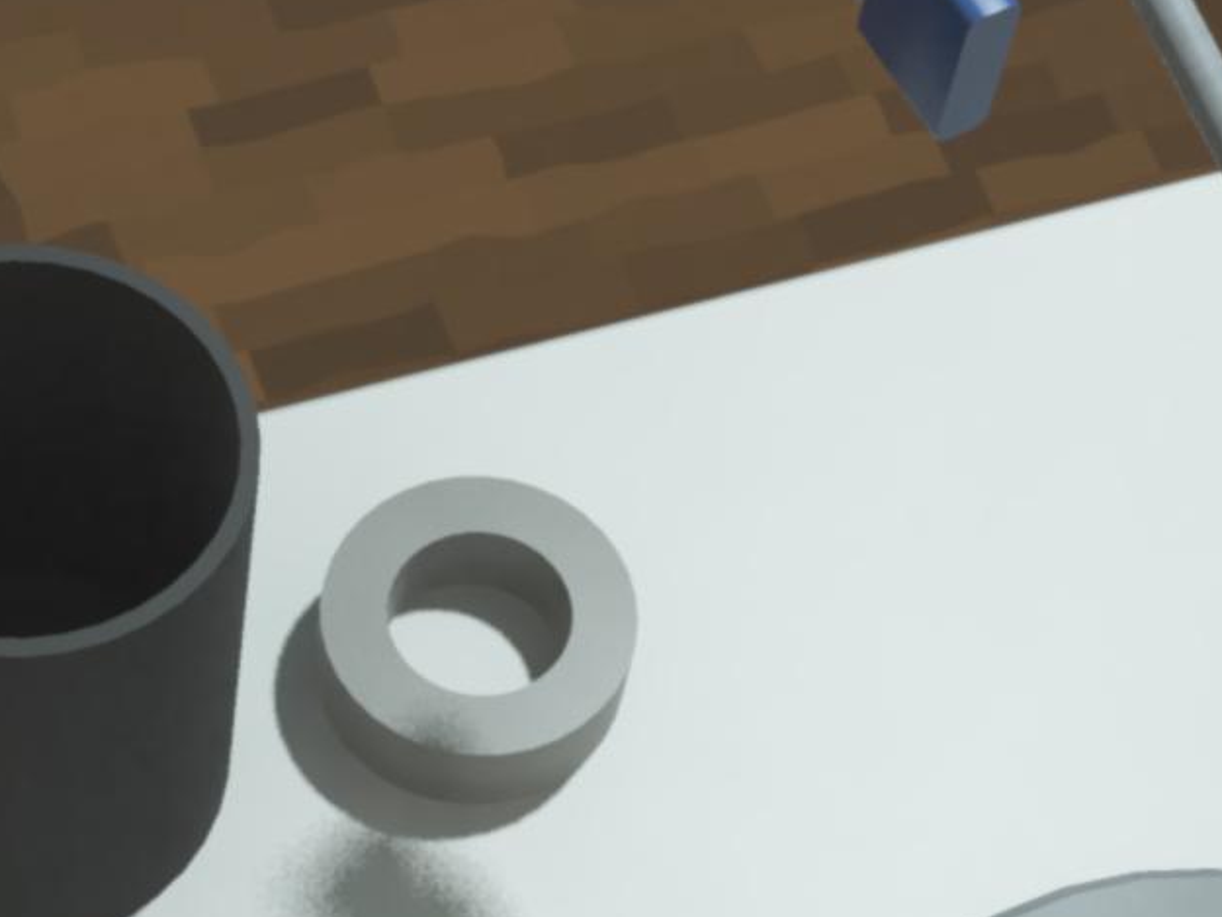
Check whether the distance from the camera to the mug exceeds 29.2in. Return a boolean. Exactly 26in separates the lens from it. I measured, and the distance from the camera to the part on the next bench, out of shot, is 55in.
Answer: False.
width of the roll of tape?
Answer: Approx. 1.8in.
